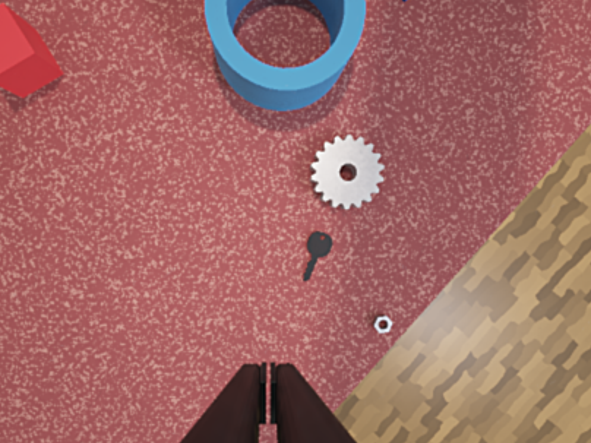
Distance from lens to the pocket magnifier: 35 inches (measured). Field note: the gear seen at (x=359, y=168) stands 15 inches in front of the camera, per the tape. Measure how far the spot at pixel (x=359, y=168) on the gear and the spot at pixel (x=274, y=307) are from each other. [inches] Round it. I get 7 inches.
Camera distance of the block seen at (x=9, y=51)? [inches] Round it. It's 12 inches away.
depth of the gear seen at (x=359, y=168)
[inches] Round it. Based on your figure, 15 inches.
